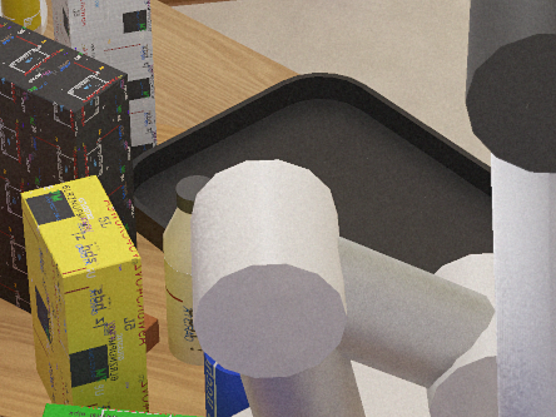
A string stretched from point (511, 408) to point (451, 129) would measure 214 cm.
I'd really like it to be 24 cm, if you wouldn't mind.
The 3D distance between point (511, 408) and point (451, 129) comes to 214 cm.
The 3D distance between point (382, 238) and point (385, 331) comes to 58 cm.
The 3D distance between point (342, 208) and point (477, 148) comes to 138 cm.
